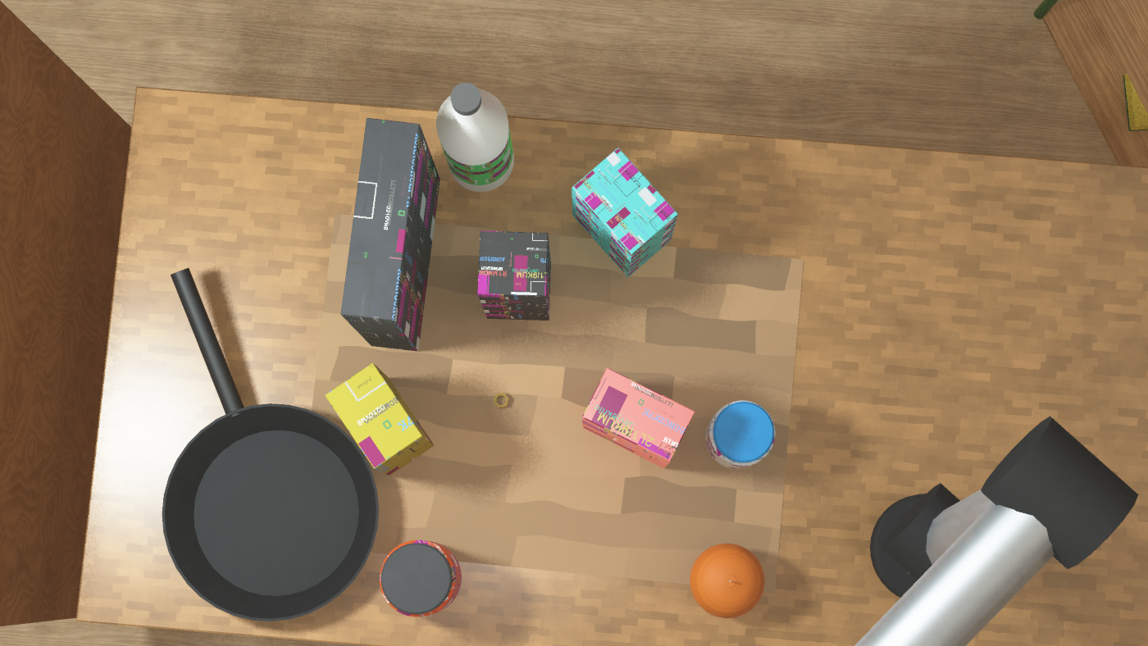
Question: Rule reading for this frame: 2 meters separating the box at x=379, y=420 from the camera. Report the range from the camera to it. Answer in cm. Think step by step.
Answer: Distance = 200.0 cm (as stated)
There's nothing to calculate: the depth is 200.0 cm.
